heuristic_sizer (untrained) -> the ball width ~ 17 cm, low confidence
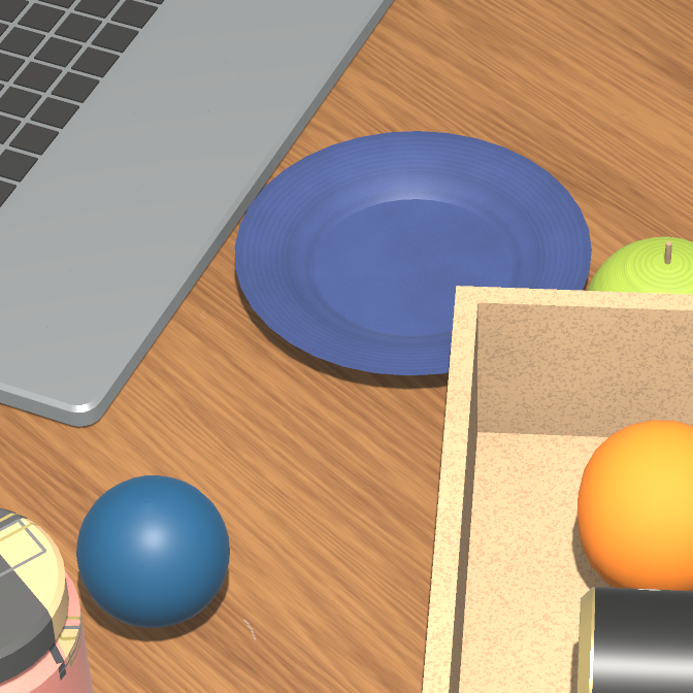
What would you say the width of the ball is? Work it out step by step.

Distance ~ 103.1 cm
Opposite edges: (76, 551), (229, 551)
Size in pixels = 229 - 76 = 153 px
Focal length ~ 2810 px
Physical size = distance * size in pixels / focal length = 103.1 * 153 / 2810 = 5.6 cm
